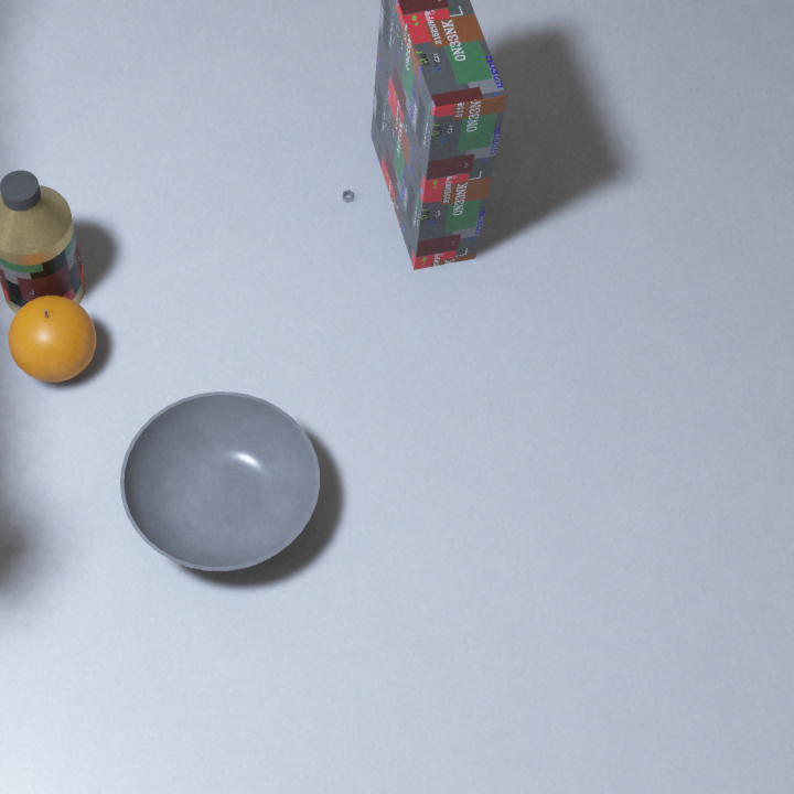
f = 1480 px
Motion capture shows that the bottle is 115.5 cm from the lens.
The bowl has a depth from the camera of 116.3 cm.
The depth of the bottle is 115.5 cm.
